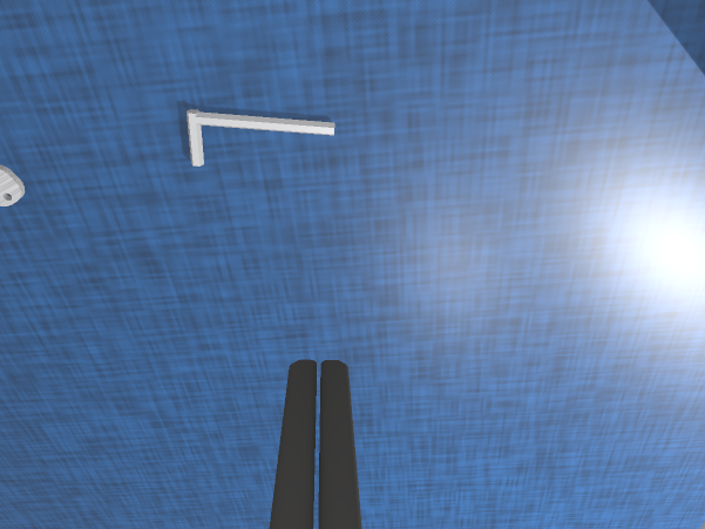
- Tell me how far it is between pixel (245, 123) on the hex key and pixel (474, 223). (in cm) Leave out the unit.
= 12.1
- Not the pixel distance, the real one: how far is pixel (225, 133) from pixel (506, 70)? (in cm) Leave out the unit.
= 12.5
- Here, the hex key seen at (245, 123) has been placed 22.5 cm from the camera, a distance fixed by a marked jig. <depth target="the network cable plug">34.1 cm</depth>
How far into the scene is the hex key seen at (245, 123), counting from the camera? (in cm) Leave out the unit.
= 22.5
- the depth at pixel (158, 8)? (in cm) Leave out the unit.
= 20.3
